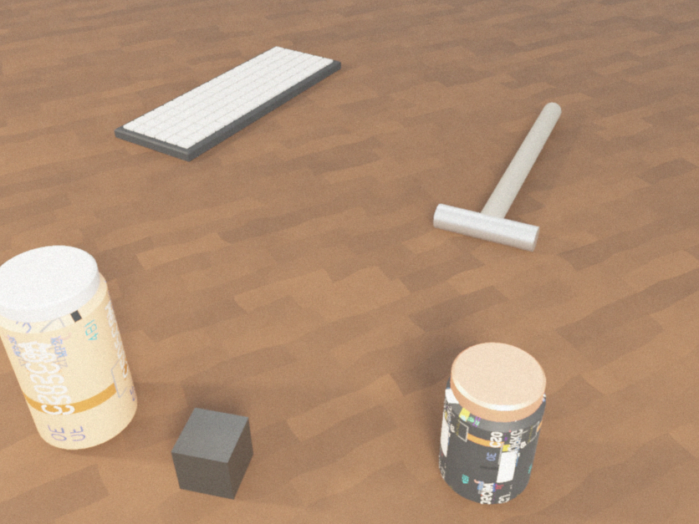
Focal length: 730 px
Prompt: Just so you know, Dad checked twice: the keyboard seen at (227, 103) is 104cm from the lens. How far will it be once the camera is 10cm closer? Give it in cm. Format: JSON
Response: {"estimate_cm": 94}

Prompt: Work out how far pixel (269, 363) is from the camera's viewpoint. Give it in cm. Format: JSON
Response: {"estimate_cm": 64.7}

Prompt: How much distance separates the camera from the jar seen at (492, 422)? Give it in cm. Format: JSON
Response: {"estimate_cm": 47.7}

